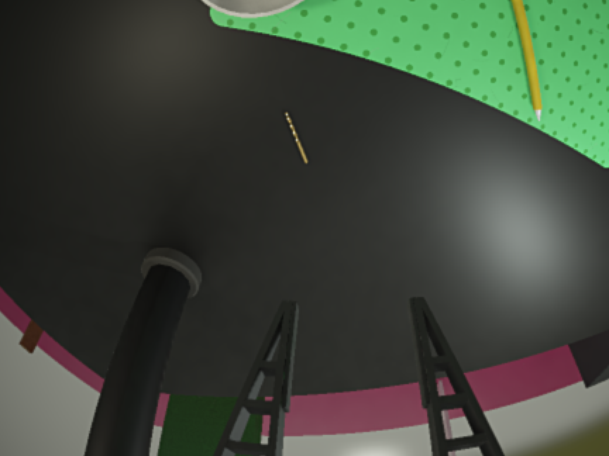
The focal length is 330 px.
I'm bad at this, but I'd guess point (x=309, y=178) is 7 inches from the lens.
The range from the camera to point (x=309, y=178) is 13.3 inches.
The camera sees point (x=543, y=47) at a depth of 8.4 inches.
